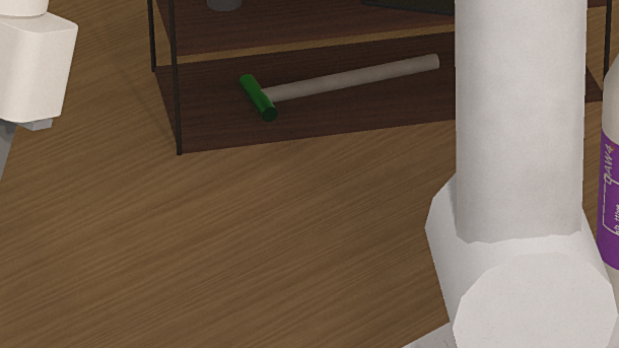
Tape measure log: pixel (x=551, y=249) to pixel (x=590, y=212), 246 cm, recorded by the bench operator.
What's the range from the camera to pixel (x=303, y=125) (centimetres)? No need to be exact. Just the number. 452
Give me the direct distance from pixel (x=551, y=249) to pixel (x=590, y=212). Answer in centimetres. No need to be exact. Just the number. 246
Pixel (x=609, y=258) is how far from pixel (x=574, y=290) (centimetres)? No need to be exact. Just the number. 37
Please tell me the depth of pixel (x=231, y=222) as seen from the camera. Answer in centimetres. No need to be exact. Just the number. 427
